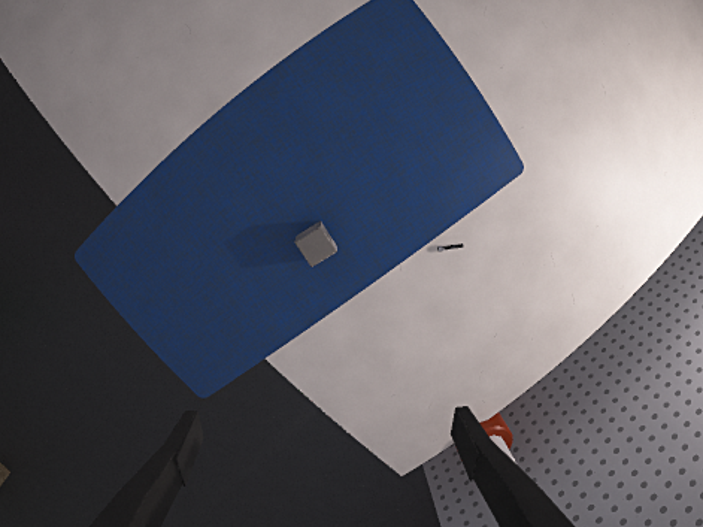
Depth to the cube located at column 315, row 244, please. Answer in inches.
16.5 inches.

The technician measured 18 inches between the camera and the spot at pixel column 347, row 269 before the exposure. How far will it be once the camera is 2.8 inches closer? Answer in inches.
15.2 inches.

